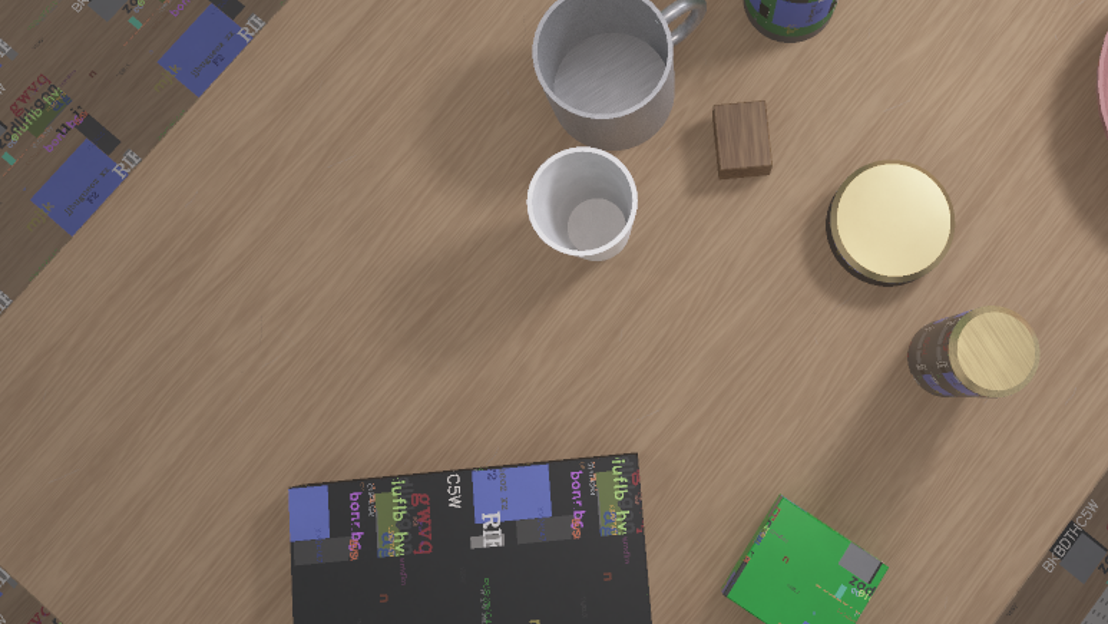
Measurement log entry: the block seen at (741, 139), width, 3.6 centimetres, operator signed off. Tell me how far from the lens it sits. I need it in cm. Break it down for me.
Physical size = 3.6 cm (given)
Edges: (716, 142), (769, 137)
Size in pixels = sqrt((769 - 716)^2 + (142 - 137)^2) = 53 px
Focal length ≈ 1130 px
Depth = focal length * physical size / size in pixels = 1130 * 3.6 / 53 = 76.8 cm
